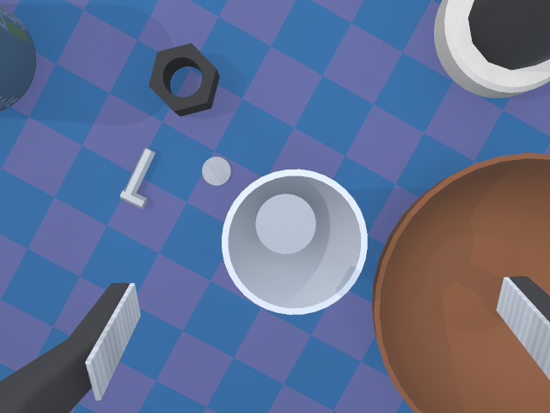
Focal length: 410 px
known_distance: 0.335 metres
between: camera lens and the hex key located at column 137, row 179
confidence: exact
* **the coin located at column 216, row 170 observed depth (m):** 0.342
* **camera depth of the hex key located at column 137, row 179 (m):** 0.335
